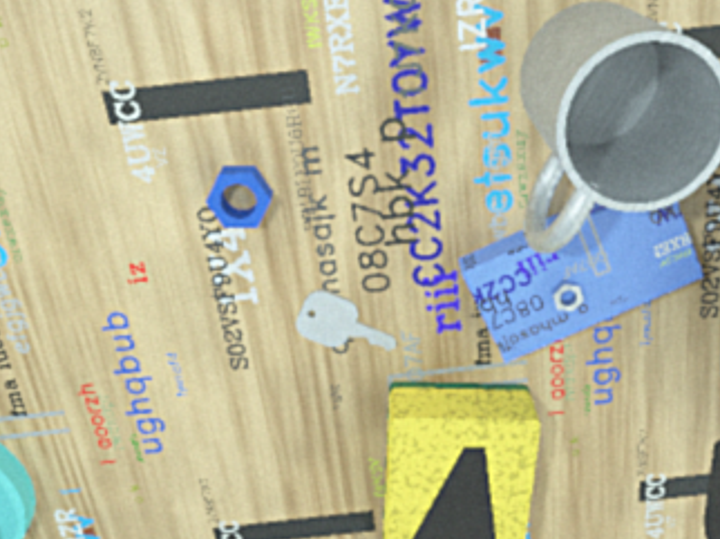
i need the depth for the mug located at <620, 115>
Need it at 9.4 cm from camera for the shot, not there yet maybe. 41.7 cm
